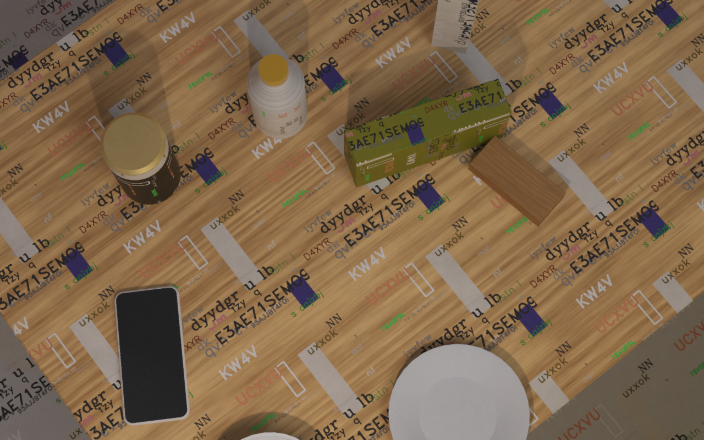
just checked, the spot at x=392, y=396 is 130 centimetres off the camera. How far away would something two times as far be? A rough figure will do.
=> 260 centimetres.
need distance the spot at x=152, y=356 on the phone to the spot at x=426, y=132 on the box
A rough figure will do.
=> 36 centimetres.
